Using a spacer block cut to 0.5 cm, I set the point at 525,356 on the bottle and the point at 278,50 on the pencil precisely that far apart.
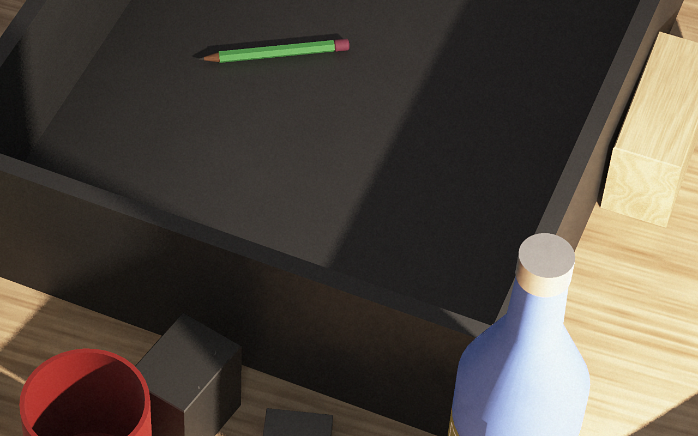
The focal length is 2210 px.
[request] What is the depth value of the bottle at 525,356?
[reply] 1.21 m
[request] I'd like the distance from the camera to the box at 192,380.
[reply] 1.39 m
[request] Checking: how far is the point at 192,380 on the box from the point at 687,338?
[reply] 0.35 m
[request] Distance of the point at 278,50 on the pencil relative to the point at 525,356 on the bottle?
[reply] That 0.5 cm doesn't fit this picture. I'd estimate 0.5 m.
